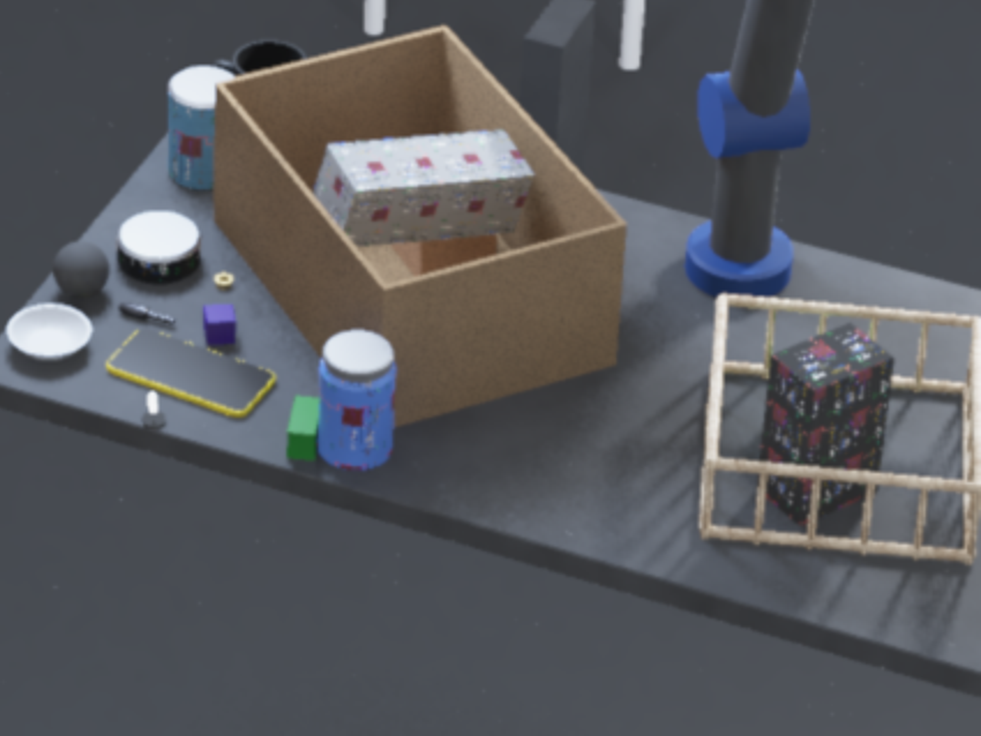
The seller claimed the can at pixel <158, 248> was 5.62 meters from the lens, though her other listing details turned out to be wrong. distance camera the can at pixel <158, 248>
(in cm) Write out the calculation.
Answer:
Physical size: about 8.1 cm
Edges: (118, 248), (199, 248)
Apparent size = 199 - 118 = 81 px
Focal length: about 4290 px
Distance = focal length * physical size / apparent size = 4290 * 8.1 / 81 = 429.0 cm
